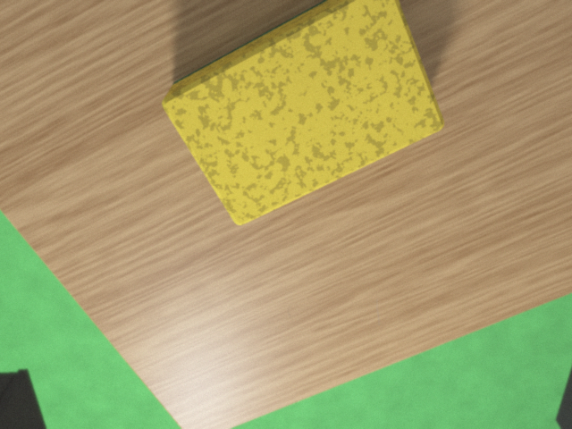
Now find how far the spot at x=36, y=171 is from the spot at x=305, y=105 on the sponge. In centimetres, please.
15.5 cm
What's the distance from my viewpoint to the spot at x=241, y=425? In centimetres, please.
130.2 cm
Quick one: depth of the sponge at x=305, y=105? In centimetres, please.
24.3 cm
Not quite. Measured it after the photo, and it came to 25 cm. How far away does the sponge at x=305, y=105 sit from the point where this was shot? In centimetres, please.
25 cm
